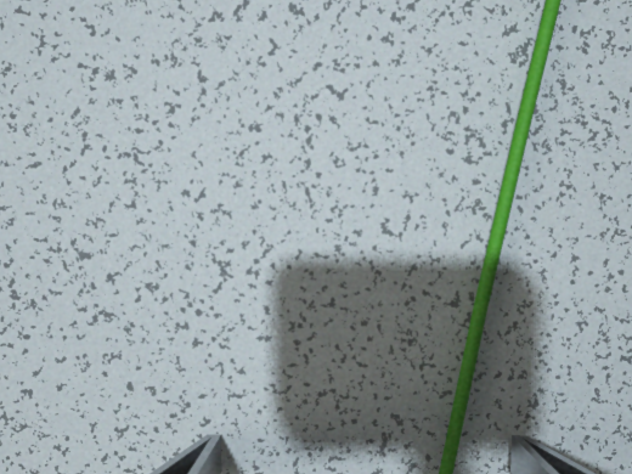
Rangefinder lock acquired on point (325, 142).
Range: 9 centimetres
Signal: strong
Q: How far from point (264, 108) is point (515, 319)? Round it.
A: around 7 centimetres
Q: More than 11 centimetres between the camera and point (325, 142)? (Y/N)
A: N
